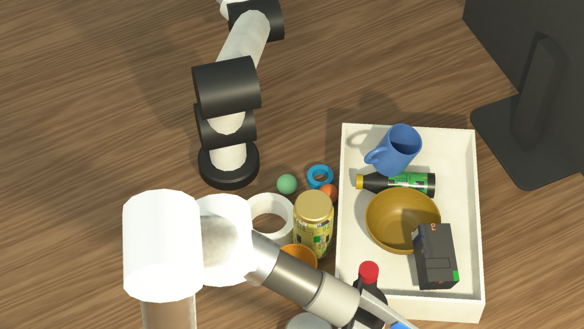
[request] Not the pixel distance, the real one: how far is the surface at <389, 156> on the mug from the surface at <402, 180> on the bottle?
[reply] roughly 0.08 m
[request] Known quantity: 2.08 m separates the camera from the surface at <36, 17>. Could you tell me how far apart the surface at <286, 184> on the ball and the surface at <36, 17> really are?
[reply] roughly 0.75 m
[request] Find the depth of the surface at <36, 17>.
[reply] 2.08 m
